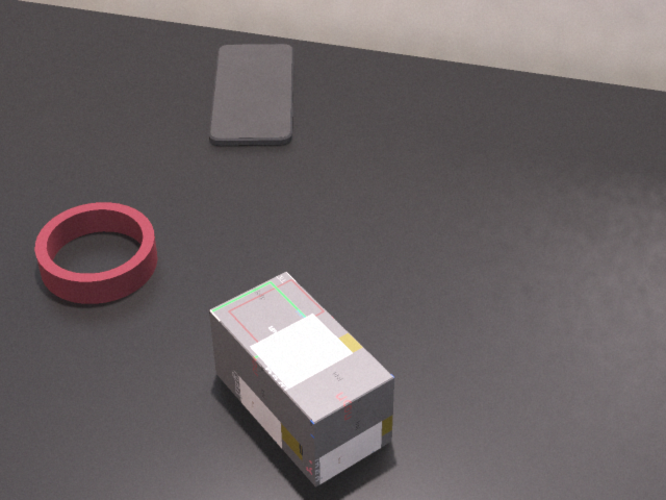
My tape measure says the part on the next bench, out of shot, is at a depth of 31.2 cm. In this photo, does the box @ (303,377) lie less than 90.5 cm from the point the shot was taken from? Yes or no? Yes.
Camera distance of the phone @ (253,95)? 111.4 cm.
